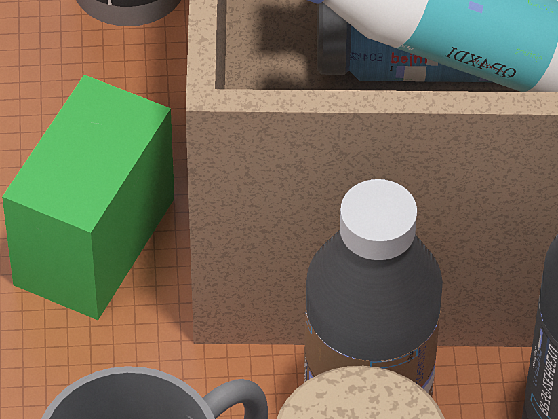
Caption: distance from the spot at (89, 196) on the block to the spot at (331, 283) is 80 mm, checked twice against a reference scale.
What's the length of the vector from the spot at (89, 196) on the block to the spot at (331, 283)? 80 mm
